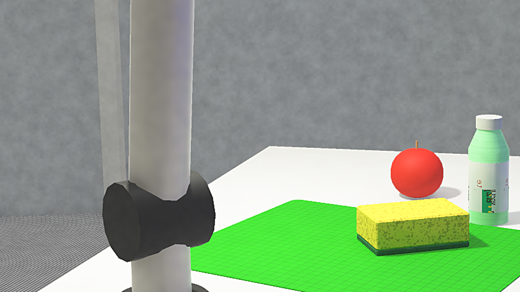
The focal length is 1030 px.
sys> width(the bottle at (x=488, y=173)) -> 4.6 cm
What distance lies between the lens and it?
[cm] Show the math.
True span ≈ 4.6 cm (your figure)
Opposite edges: (468, 170), (508, 170)
Span in the image = 508 - 468 = 40 px
Distance from the camera = focal length × true span / span in the image = 1030 × 4.6 / 40 = 118.5 cm
